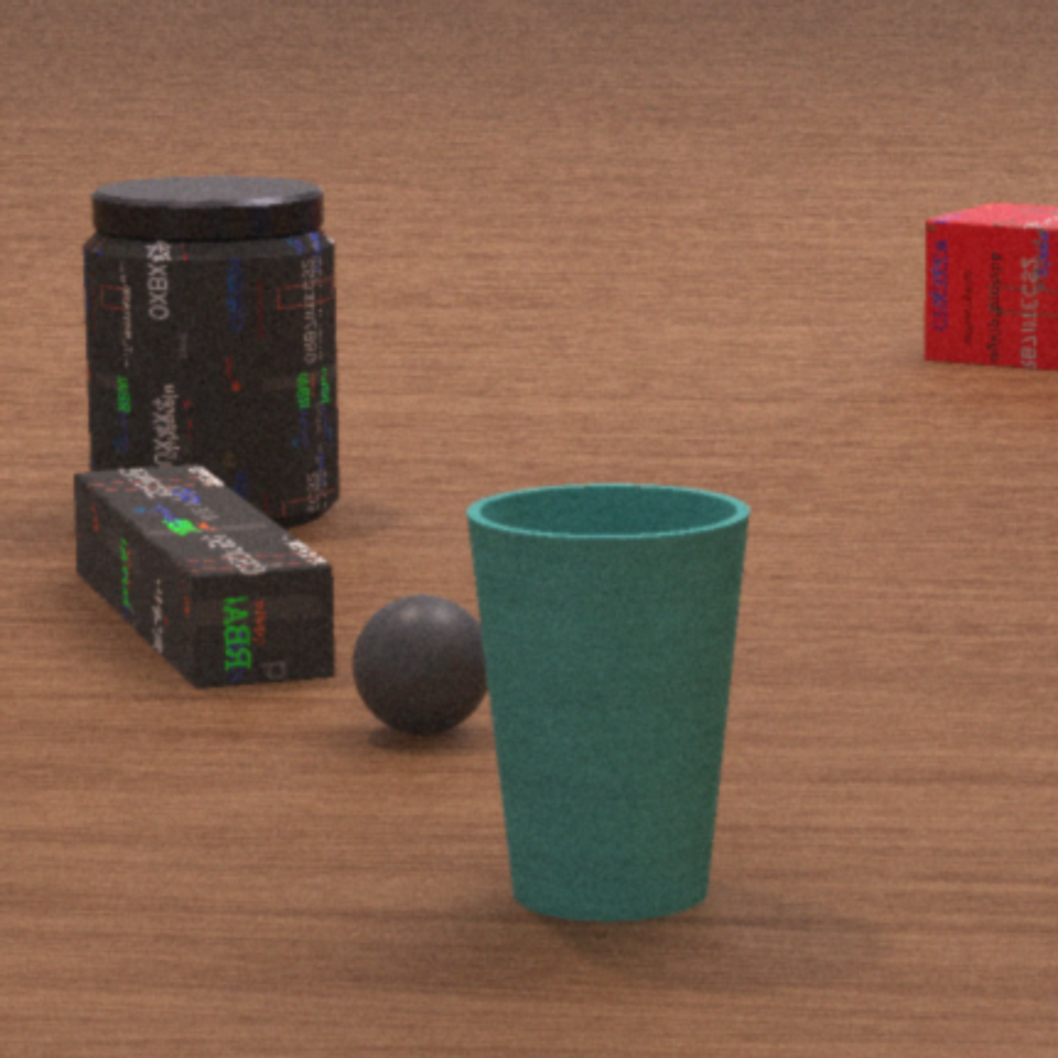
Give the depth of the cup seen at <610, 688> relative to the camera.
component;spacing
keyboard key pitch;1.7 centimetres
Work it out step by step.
Physical span ~ 11.1 cm
Endpoints: (607, 484), (607, 919)
Span in pixels = 919 - 484 = 435 px
Focal length ~ 4020 px
Distance = focal length * physical span / span in pixels = 4020 * 11.1 / 435 = 102.6 cm
